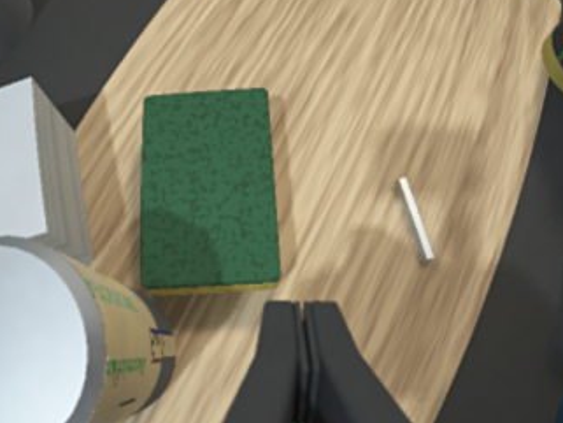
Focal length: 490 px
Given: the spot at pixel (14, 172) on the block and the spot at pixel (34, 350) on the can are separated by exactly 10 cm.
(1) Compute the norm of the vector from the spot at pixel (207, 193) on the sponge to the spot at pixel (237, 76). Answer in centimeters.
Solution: 8.6
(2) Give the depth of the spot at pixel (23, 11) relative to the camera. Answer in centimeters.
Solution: 26.3
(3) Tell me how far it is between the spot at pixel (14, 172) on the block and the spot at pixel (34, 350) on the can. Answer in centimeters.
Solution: 10
